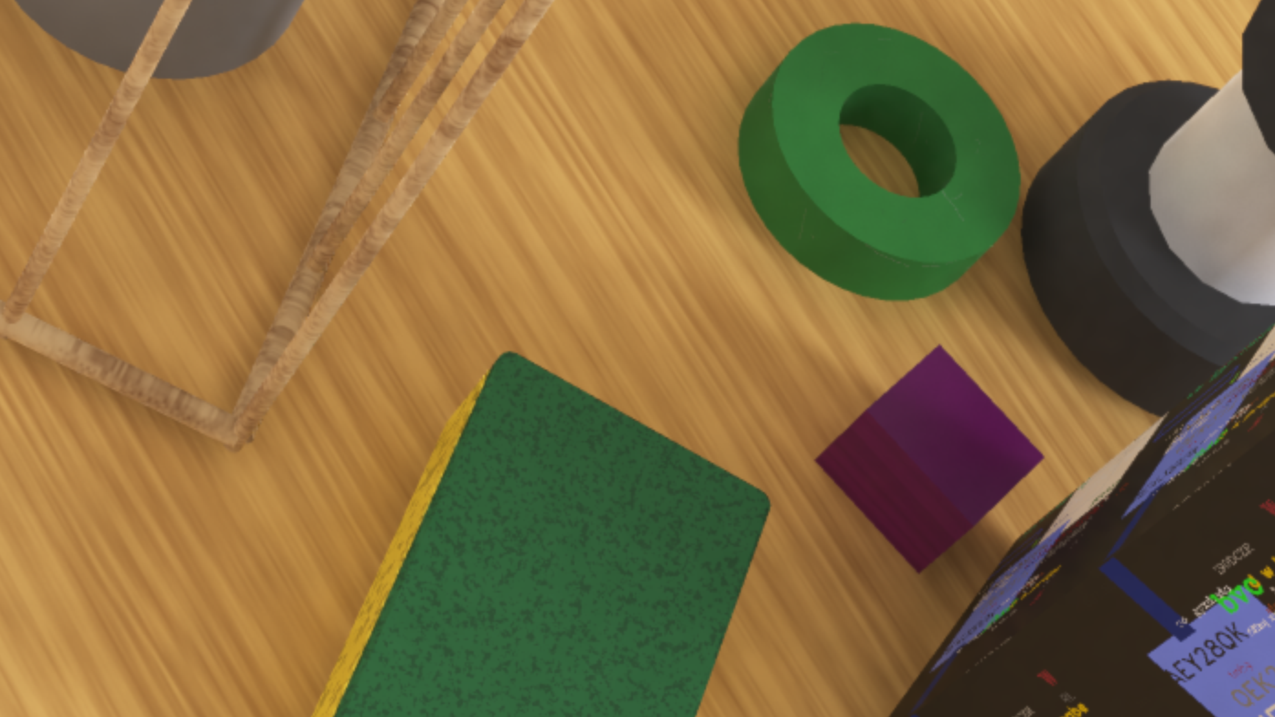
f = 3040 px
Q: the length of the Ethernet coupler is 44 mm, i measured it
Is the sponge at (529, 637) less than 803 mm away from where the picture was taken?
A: yes
